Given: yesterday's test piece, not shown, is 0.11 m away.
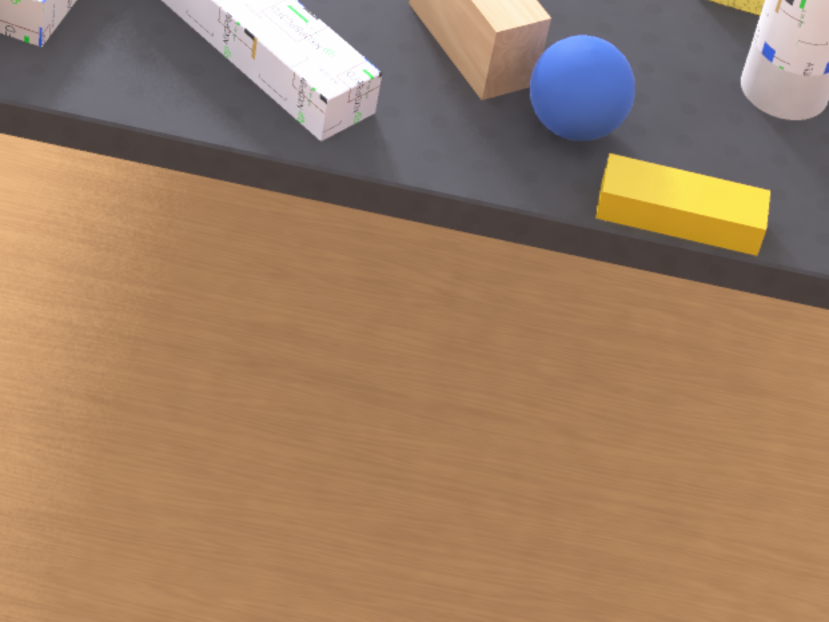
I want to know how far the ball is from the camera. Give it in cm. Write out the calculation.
Physical size ~ 6.5 cm
Edges: (530, 88), (634, 88)
Size in pixels = 634 - 530 = 104 px
Focal length ~ 2340 px
Distance = focal length * physical size / size in pixels = 2340 * 6.5 / 104 = 146.2 cm
